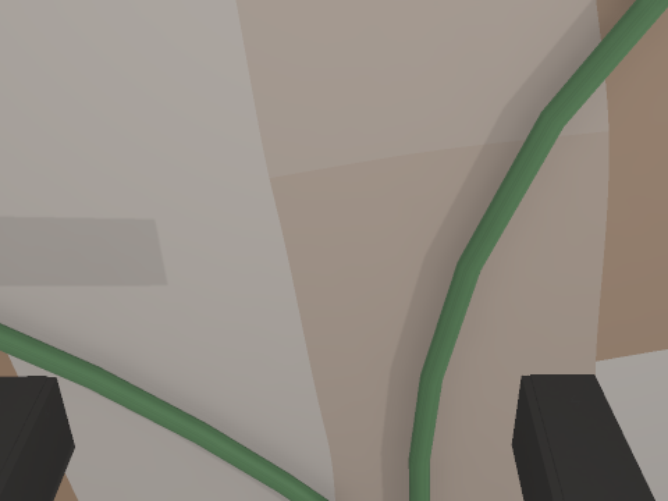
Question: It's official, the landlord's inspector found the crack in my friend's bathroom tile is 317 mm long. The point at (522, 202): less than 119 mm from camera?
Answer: No

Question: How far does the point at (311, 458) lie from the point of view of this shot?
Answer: 179 mm

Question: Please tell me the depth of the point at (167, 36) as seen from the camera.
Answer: 130 mm

